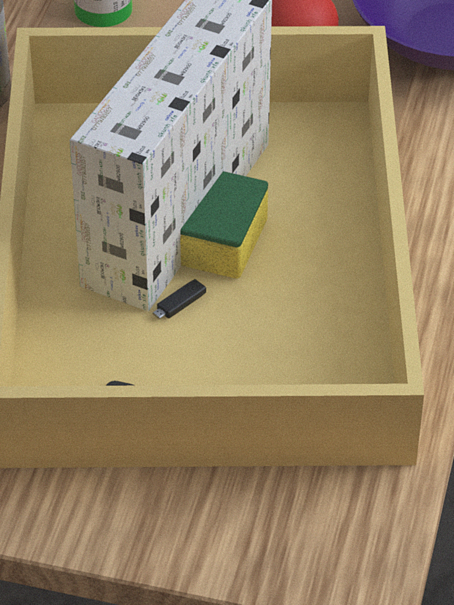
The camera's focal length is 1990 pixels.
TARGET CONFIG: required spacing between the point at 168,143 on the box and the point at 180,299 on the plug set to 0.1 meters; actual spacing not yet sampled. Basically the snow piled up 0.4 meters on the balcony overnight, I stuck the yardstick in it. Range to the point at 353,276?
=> Approximately 1.52 meters.
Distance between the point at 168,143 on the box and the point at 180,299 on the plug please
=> Approximately 0.13 meters.
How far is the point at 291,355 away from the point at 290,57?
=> Approximately 0.29 meters.
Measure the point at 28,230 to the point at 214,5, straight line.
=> Approximately 0.23 meters.
